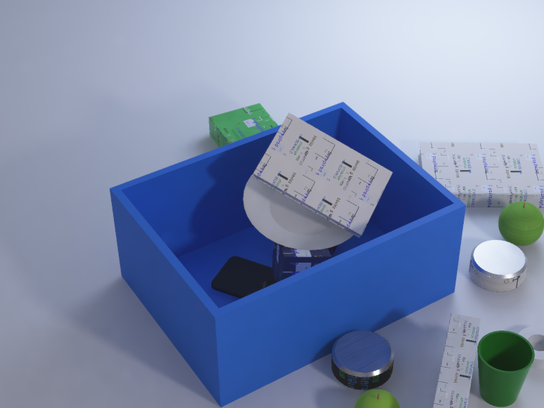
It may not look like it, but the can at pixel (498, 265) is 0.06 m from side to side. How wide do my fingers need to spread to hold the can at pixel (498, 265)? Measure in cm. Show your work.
True span = 6.0 cm (as stated)
No estimate is needed, so the answer is 6.0 cm.
